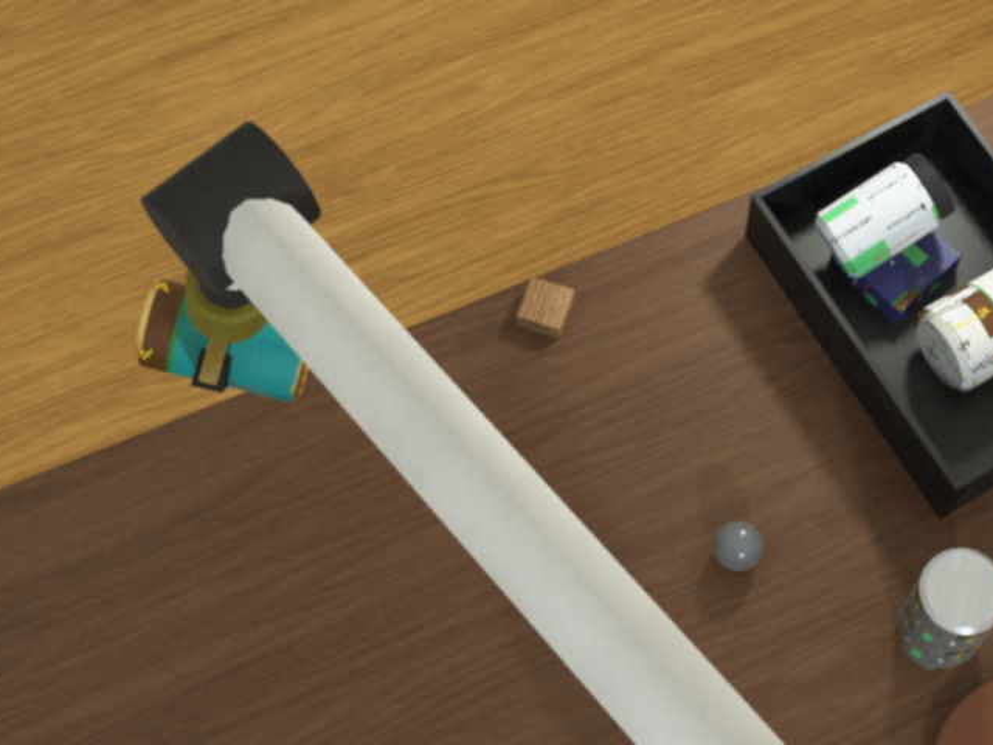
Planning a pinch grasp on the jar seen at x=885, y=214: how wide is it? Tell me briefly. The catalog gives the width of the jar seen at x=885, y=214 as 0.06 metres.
The answer is 0.06 metres.
